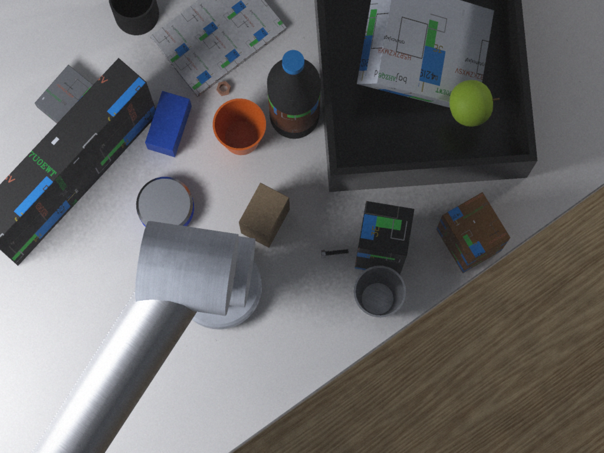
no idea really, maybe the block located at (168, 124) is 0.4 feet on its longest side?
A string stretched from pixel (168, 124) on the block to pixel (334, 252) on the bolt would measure 1 foot.
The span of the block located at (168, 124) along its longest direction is 0.3 feet.
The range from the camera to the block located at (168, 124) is 8.4 feet.
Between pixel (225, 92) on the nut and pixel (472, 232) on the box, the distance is 1.5 feet.
